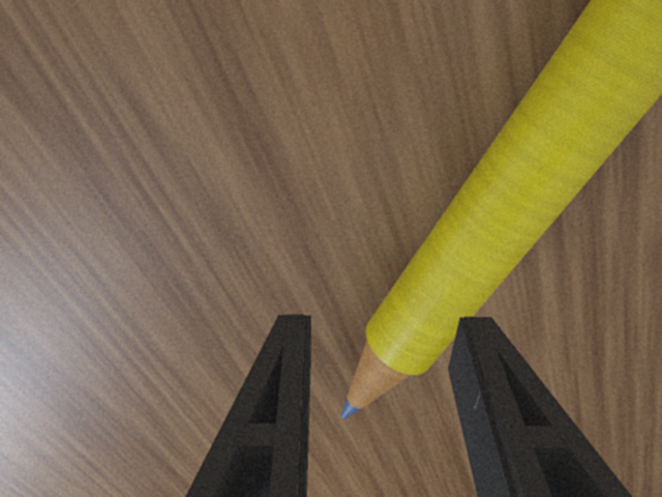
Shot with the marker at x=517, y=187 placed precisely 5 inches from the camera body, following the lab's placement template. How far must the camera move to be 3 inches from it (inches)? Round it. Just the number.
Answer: 2
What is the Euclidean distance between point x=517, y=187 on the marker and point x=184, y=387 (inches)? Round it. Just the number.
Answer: 6
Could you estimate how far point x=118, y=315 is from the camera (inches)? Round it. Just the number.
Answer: 7
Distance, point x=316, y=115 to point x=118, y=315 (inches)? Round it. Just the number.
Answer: 4
